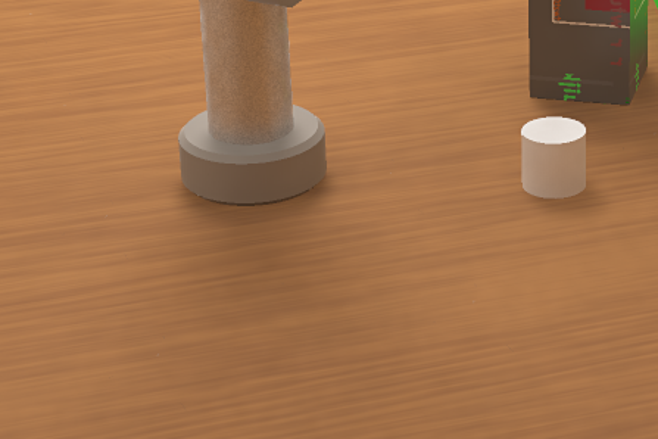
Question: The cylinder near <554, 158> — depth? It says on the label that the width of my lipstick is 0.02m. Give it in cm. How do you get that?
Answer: Actual size ≈ 4.0 cm
Endpoints: (521, 157), (585, 157)
Apparent size = 585 − 521 = 64 px
Focal length ≈ 2340 px
Distance from the camera = focal length × actual size ÷ apparent size = 2340 × 4.0 ÷ 64 = 146.2 cm
